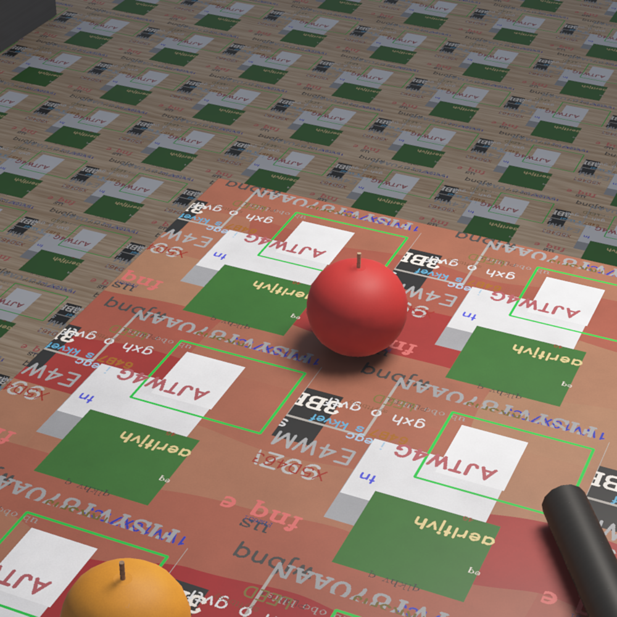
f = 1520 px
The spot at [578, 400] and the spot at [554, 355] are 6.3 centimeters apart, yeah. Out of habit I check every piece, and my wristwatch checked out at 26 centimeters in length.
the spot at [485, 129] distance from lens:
349 centimeters
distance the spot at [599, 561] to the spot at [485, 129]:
255.5 centimeters
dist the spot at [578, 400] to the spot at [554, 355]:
6.3 centimeters
